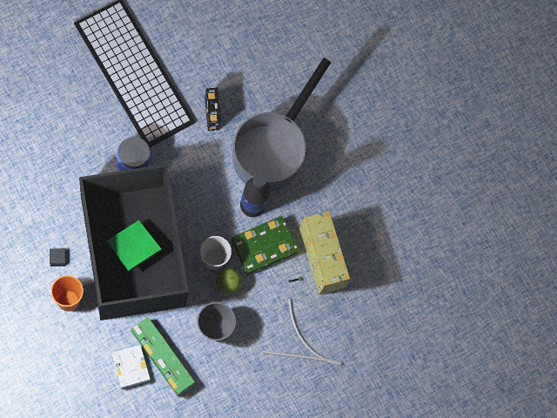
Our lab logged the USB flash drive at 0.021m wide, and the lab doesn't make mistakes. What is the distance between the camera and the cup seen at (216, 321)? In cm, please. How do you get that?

True span ~ 8.9 cm
Endpoints: (203, 308), (230, 335)
Span in the image = sqrt((230 - 203)**2 + (335 - 308)**2) = 38 px
Focal length ~ 1700 px
Depth = focal length * true span / span in the image = 1700 * 8.9 / 38 = 398.2 cm
